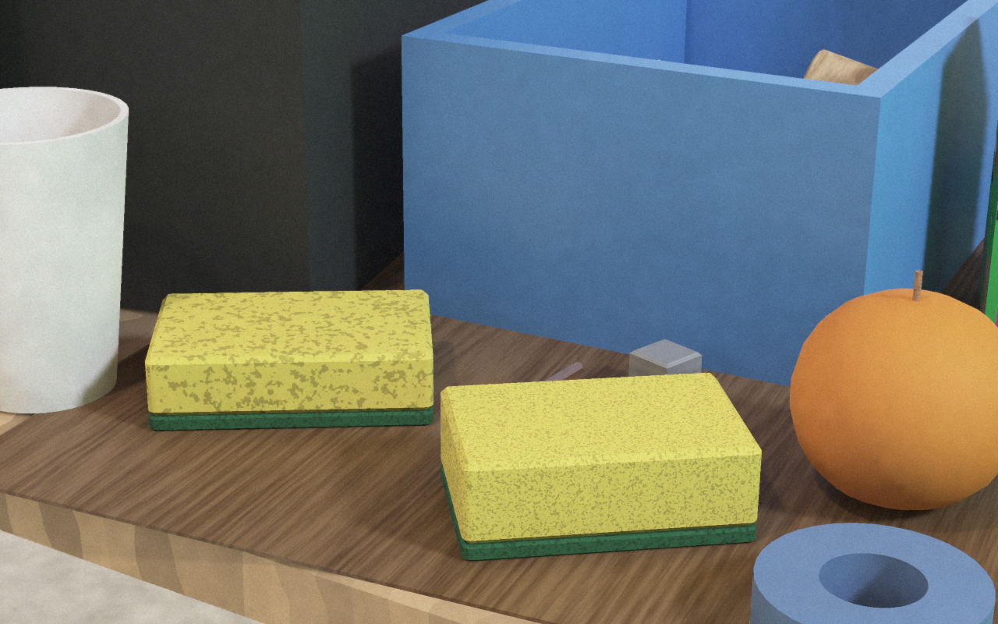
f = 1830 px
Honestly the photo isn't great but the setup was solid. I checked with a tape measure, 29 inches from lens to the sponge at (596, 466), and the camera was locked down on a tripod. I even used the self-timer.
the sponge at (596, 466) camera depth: 29 inches
